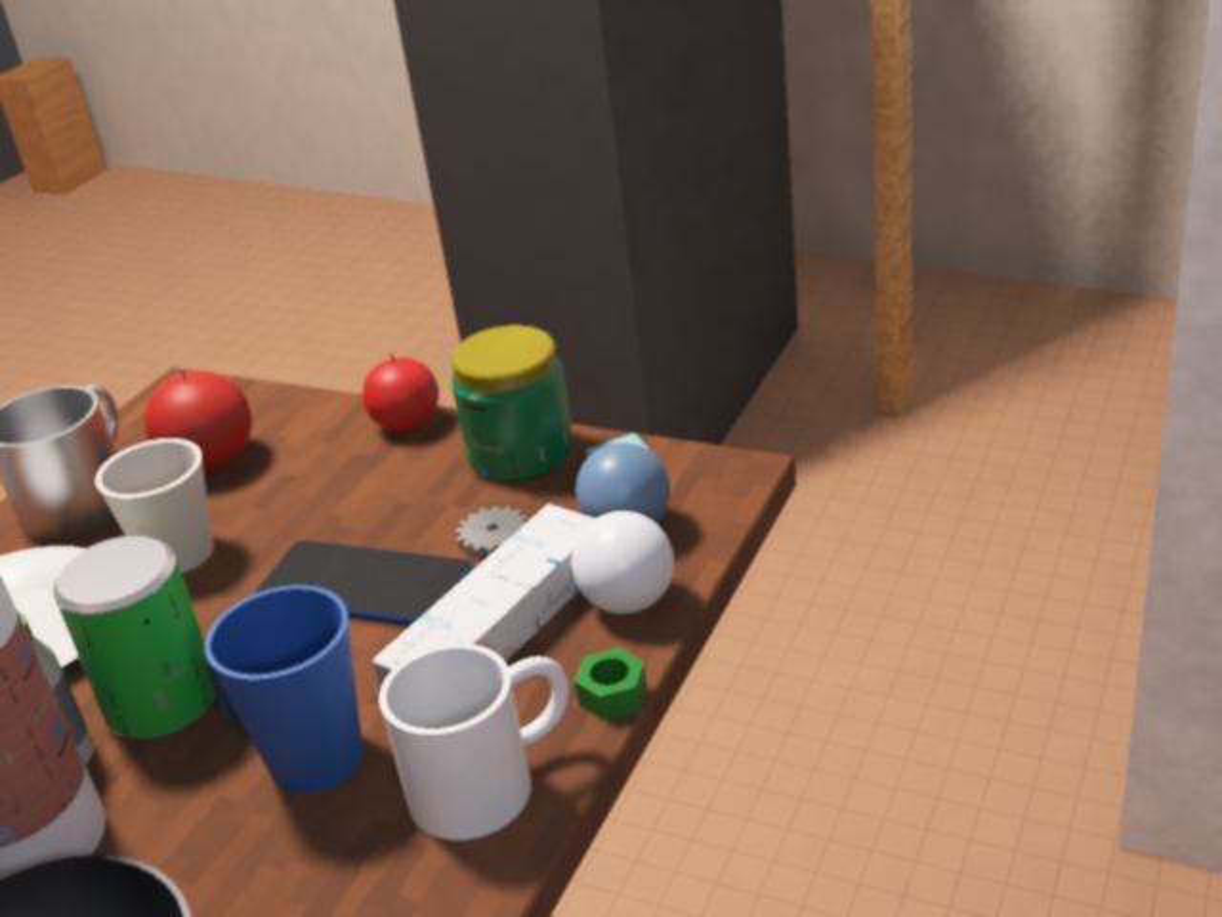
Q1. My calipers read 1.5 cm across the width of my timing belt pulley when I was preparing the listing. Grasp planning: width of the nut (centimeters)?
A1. 4.2

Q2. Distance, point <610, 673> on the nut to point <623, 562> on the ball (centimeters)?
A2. 7.1

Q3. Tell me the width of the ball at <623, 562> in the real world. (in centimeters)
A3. 6.4

